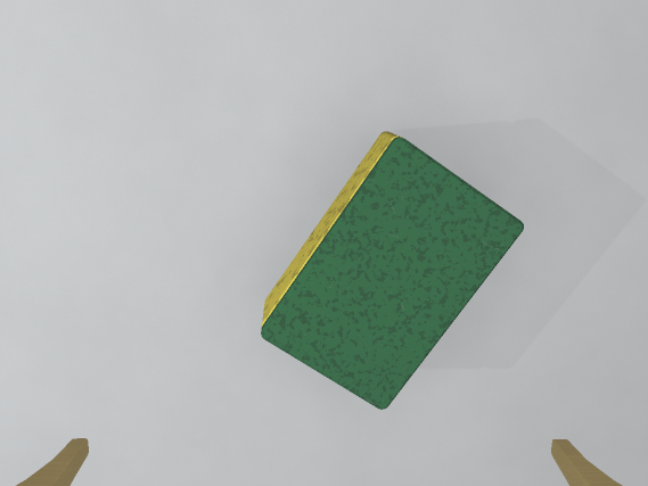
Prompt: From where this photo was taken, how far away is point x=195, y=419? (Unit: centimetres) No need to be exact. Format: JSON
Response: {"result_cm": 27}

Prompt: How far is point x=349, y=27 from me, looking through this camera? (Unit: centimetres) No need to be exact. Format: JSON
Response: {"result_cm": 23}

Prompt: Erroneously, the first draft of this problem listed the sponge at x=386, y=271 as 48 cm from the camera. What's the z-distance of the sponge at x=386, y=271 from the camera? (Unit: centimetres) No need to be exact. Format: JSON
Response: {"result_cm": 22}

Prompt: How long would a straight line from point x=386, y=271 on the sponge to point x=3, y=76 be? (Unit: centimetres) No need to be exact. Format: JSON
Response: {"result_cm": 16}

